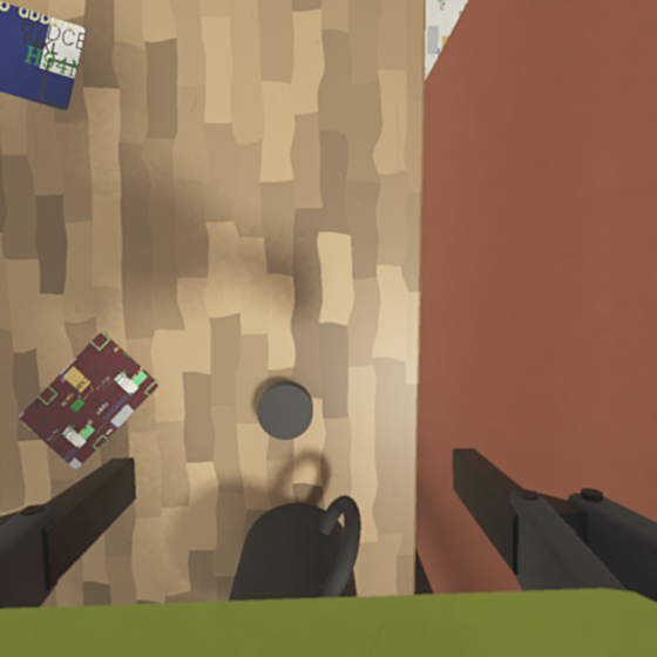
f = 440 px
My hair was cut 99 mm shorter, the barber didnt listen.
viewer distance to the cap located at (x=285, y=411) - 299 mm.
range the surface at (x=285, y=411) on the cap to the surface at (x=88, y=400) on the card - 139 mm.
